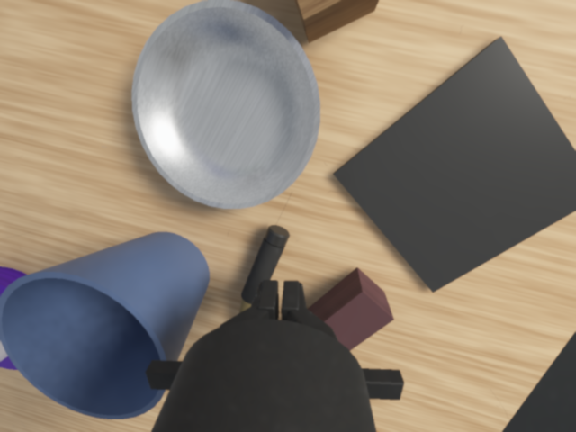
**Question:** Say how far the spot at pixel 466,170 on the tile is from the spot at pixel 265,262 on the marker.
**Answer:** Around 5 in.

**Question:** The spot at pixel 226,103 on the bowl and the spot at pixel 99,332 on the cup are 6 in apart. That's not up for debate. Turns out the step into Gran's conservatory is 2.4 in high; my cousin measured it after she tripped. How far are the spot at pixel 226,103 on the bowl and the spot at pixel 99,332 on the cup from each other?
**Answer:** Straight line: 6 in.

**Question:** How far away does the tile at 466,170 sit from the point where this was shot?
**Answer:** The depth is 6 in.

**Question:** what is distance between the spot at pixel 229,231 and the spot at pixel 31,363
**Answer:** Straight line: 5 in.

